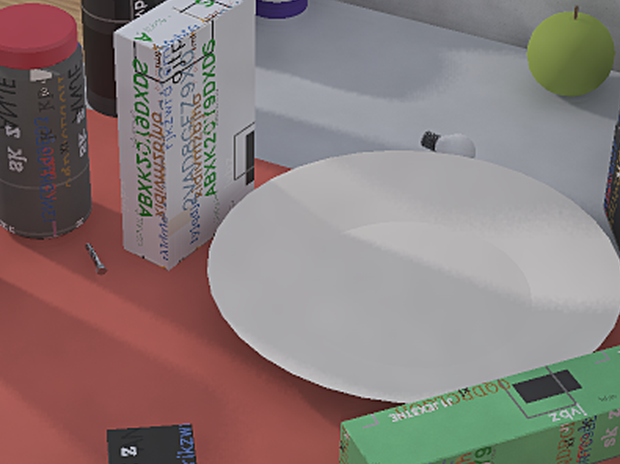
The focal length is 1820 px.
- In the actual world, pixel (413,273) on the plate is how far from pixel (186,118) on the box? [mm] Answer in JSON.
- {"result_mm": 176}
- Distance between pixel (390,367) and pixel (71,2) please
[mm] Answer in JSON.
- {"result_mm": 1976}
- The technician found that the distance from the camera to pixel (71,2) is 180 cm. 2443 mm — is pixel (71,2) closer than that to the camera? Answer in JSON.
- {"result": true}
